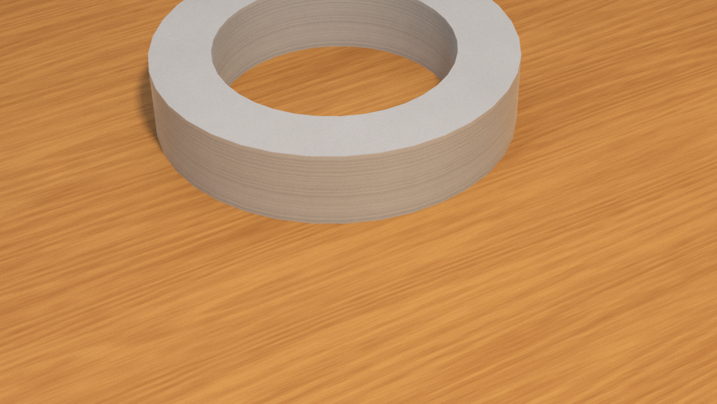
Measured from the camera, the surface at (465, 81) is 15.8in away.
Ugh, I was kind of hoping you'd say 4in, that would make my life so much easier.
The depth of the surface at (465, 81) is 15.8in.
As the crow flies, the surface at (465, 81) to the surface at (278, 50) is 3.2in.
